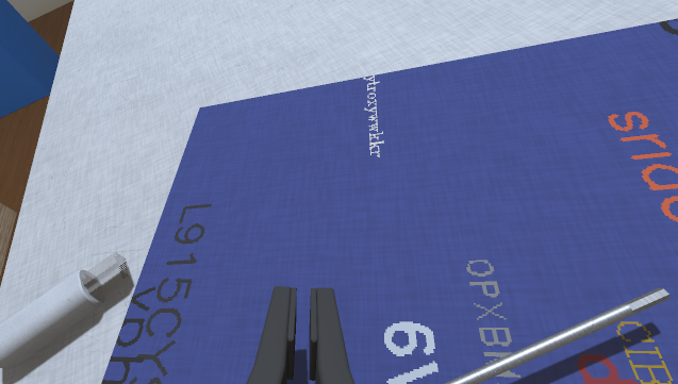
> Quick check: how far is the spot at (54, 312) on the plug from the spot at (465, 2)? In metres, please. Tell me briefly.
Around 0.251 m, point to point.
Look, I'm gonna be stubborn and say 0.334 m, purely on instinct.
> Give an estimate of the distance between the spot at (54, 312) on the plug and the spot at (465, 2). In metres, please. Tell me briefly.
I get 0.251 m.
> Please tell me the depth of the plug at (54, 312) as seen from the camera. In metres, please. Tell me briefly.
0.125 m.
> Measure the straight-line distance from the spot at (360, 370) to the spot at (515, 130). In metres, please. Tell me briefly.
It's about 0.109 m.
